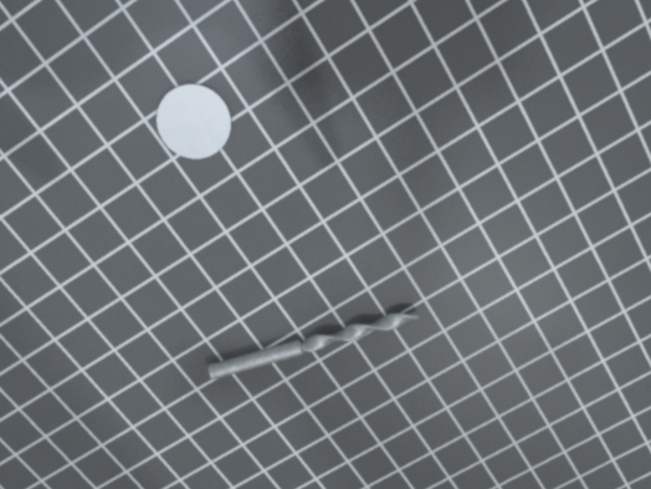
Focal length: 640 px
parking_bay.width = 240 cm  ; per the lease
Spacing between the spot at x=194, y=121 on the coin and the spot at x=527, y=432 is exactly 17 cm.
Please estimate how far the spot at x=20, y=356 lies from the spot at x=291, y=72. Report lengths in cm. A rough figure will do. 14 cm.
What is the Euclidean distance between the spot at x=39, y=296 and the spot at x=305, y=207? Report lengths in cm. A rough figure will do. 10 cm.
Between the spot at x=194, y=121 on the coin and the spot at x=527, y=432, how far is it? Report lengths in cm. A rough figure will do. 17 cm.
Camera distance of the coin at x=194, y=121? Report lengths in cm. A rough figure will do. 20 cm.
